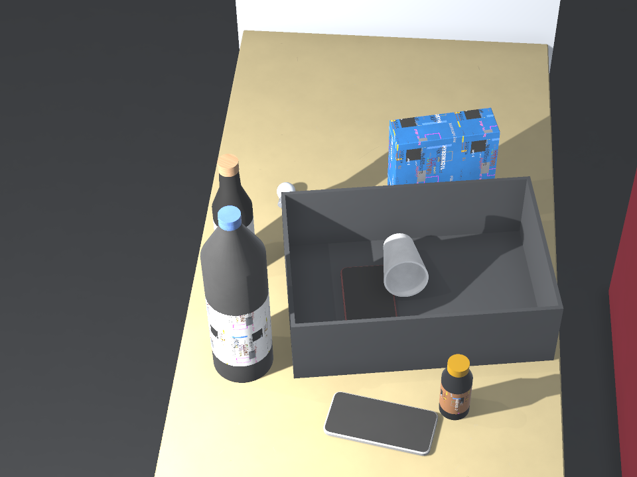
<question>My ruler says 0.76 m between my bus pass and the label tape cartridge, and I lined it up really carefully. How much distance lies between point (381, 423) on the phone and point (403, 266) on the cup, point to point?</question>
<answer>Around 0.29 m.</answer>
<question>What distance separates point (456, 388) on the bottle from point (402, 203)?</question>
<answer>Around 0.35 m.</answer>
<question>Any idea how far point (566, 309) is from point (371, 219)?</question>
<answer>Around 0.98 m.</answer>
